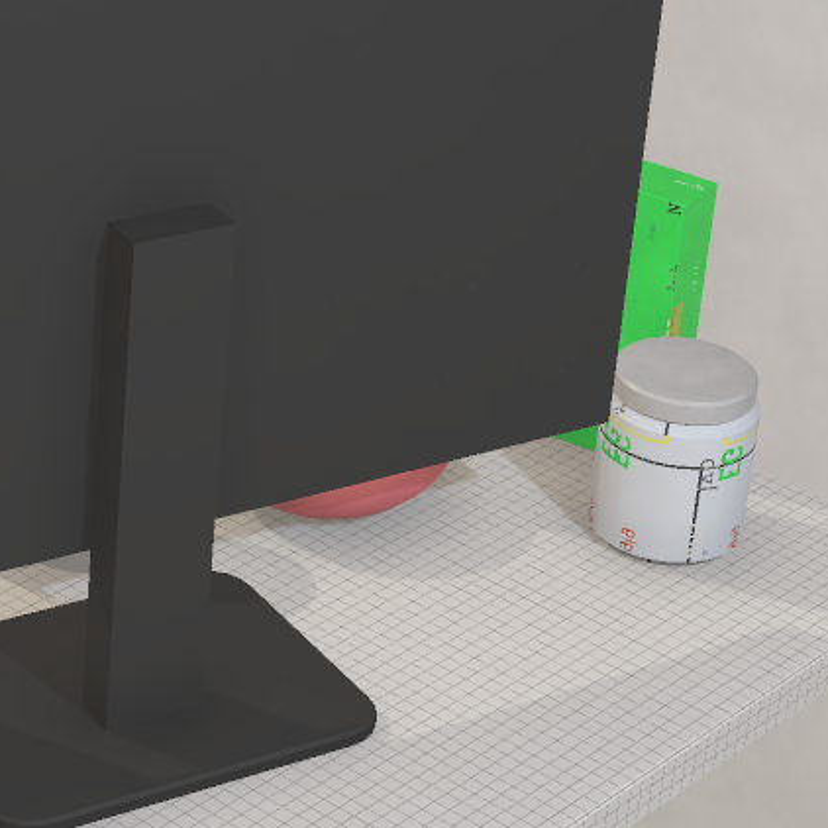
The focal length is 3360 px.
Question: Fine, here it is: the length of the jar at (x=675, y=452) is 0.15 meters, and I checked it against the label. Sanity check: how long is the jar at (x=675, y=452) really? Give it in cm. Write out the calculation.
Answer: True size = 15.0 cm (your figure)
No estimate is needed, so the answer is 15.0 cm.
